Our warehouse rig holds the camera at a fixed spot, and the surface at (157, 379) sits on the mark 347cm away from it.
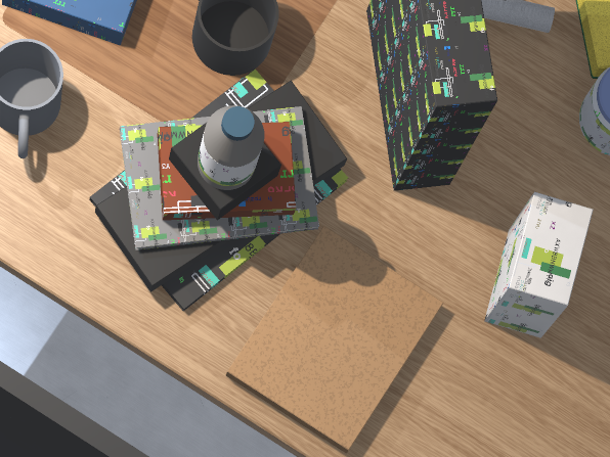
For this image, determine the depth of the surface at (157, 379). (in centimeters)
347cm
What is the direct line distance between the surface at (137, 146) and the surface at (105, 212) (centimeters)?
~6cm
